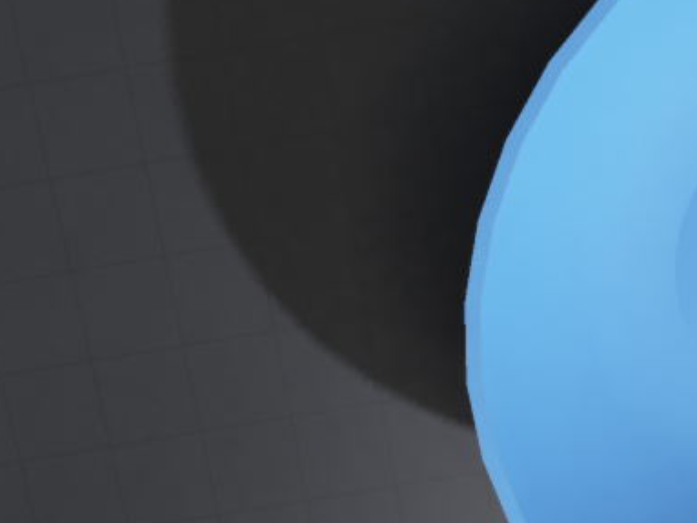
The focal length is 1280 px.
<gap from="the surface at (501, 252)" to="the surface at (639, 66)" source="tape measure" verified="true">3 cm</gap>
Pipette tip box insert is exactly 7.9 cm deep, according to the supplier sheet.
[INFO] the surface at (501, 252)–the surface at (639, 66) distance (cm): 3
